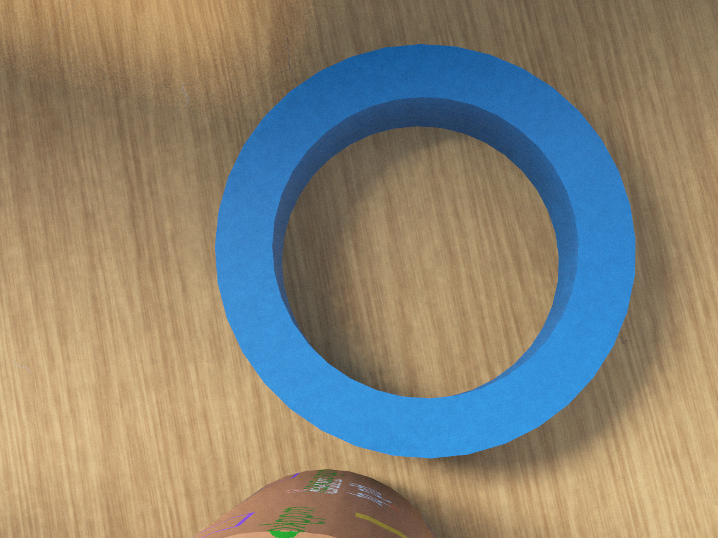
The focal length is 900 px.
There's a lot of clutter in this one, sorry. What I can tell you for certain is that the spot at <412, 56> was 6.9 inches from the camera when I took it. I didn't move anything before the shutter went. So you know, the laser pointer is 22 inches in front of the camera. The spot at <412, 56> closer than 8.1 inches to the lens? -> Yes
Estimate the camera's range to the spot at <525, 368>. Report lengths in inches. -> 6.5
